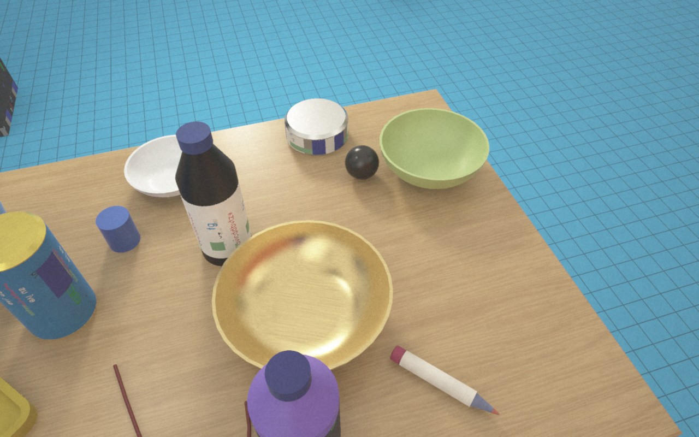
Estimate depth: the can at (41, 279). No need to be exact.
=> 17 inches or so.
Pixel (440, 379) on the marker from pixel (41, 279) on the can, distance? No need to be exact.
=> Looks like 14 inches.
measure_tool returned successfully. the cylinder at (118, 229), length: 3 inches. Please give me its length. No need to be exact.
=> 3 inches.
